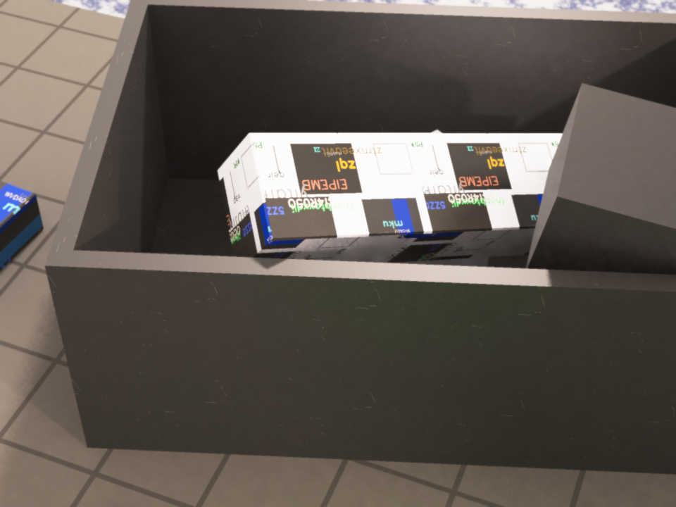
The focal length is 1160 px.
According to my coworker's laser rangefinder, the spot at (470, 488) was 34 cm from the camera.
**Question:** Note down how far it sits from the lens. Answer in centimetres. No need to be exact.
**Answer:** 34 cm.

